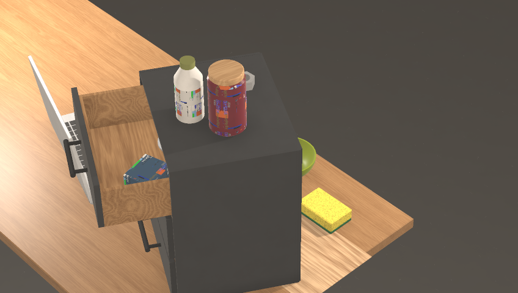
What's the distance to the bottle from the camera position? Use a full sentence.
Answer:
The bottle sits 2.53 metres from the camera.
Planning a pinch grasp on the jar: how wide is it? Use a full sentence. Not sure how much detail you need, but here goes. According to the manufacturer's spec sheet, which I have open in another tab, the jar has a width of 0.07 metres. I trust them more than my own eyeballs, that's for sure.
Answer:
The width of the jar is 0.07 metres.
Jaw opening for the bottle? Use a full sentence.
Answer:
Edge to edge, the bottle spans 0.05 metres.
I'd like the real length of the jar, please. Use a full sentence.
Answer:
The longest visible dimension of the jar is 0.15 metres.
